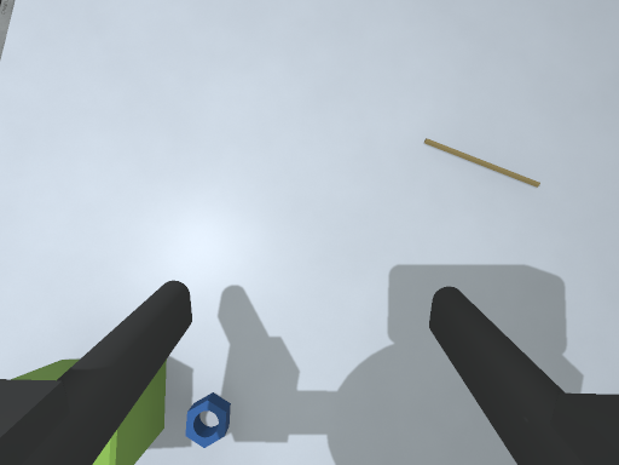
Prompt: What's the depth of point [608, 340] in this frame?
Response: ~0.172 metres.

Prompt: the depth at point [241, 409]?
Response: ~0.158 metres.

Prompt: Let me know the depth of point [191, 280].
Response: ~0.165 metres.

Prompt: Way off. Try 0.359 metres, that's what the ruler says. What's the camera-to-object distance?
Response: 0.359 metres.

